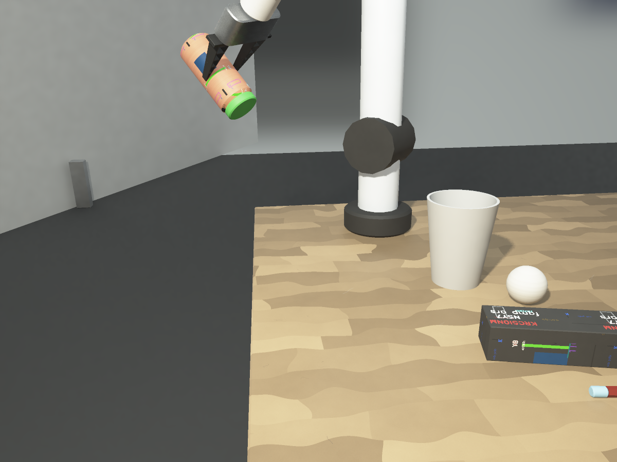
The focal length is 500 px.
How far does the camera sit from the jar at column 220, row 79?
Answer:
~86 cm
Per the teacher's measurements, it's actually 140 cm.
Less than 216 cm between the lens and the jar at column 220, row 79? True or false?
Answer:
True
